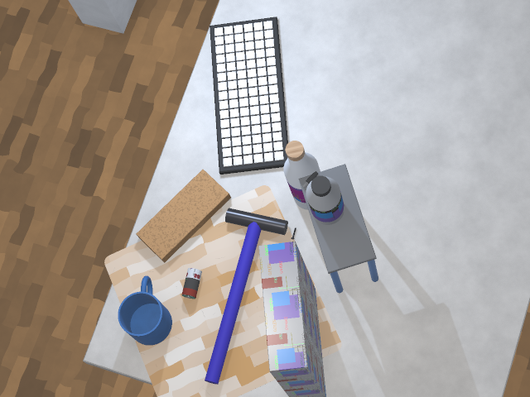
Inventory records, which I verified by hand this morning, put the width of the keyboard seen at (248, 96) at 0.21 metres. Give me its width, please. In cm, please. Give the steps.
Actual size ≈ 21.0 cm (given)
There's nothing to calculate: the width is 21.0 cm.
